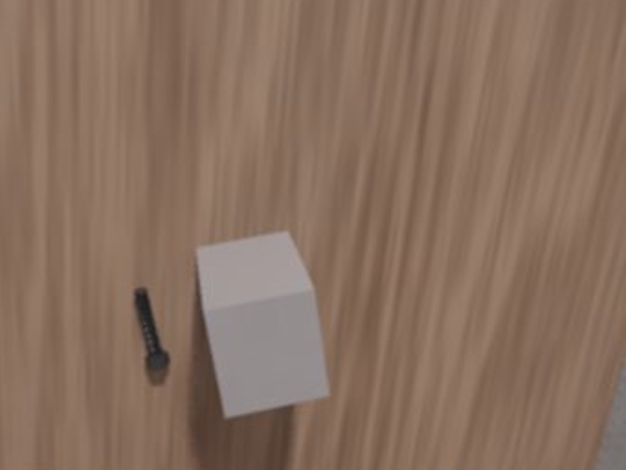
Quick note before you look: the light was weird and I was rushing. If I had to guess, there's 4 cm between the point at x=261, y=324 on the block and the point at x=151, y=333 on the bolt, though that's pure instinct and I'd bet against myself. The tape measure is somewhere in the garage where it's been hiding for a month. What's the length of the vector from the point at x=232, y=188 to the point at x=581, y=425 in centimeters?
Approximately 15 cm.
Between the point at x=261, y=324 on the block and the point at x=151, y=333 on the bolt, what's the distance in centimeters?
Approximately 5 cm.
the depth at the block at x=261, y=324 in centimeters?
Approximately 18.5 cm.
